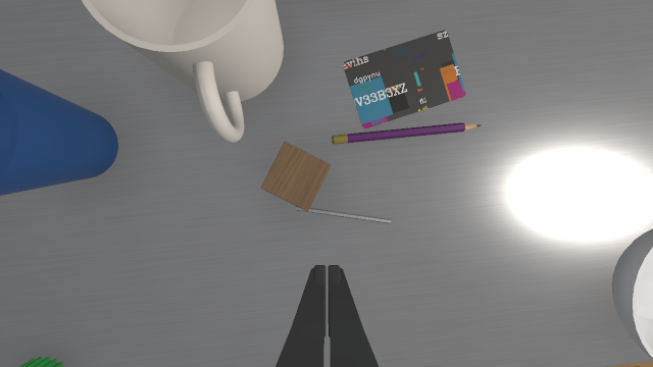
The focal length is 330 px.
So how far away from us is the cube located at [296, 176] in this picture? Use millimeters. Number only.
218
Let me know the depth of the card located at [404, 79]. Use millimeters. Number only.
254
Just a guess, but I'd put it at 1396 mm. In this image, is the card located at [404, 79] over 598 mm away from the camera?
No.
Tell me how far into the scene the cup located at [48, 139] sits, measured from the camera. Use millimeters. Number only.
170
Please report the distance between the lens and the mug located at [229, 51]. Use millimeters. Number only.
161
